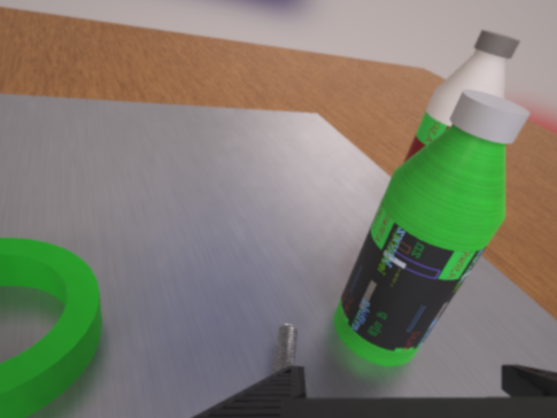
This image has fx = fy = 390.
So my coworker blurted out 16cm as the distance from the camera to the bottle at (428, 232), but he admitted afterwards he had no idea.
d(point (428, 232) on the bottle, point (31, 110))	42cm
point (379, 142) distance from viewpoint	279cm
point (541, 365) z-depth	26cm
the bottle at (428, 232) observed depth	18cm
